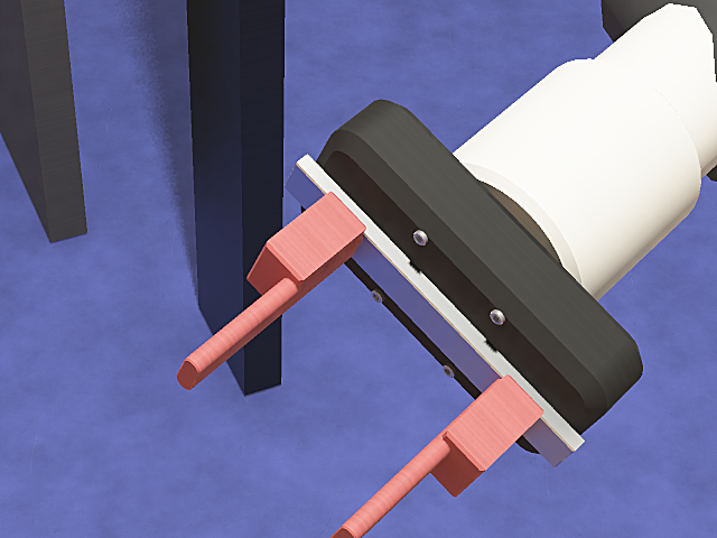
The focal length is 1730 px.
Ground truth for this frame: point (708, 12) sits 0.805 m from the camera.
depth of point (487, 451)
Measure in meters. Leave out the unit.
0.695
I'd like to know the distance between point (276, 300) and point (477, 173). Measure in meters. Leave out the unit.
0.104
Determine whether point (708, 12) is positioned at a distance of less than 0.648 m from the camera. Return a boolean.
false
